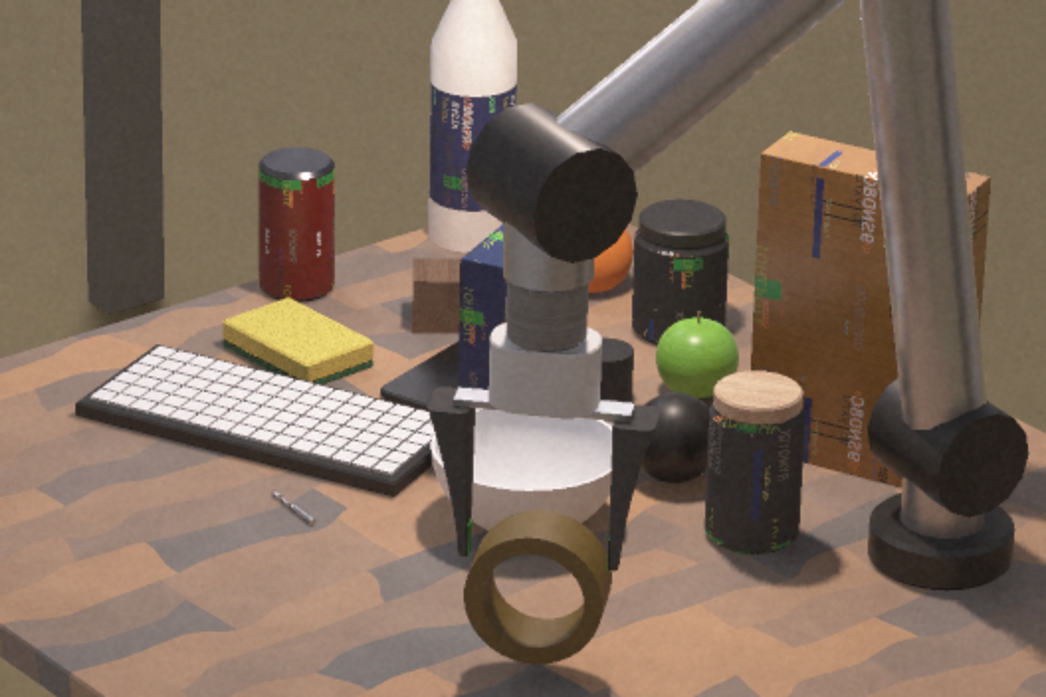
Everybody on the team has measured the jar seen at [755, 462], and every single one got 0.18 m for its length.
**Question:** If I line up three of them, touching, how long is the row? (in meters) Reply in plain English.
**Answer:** Going by the figure you gave, it's 0.54 m.

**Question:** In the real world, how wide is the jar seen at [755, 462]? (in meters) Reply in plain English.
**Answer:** 0.09 m wide.

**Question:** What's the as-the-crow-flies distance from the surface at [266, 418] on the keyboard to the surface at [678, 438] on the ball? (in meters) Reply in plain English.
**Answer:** It comes to 0.44 m.

